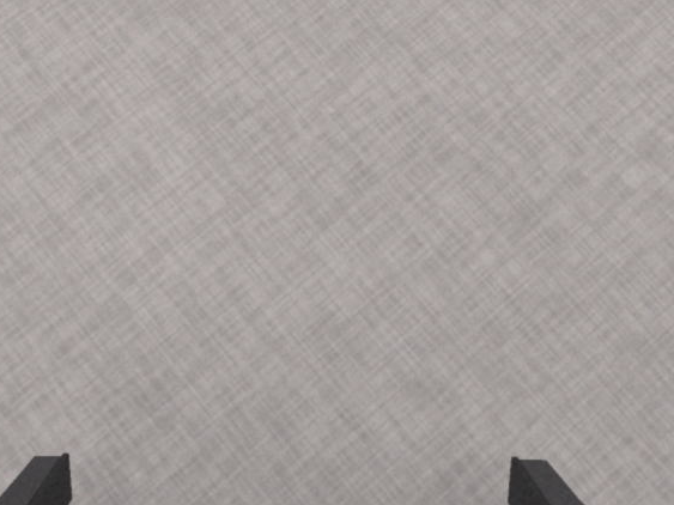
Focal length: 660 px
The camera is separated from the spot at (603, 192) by 7.2 in.
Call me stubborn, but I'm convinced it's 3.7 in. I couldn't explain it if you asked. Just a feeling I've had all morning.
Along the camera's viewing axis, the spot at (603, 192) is 7.2 in out.
